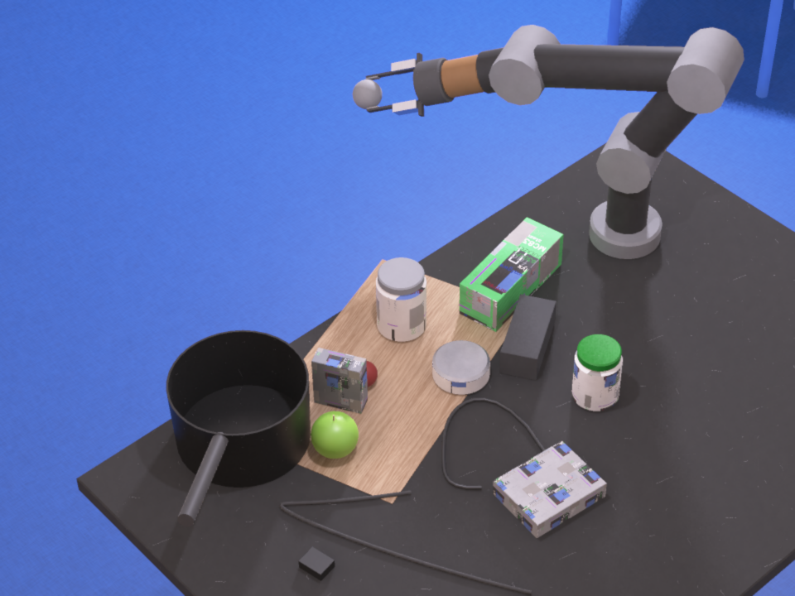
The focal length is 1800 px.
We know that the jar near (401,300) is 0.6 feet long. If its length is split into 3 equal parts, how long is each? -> 0.2 feet.
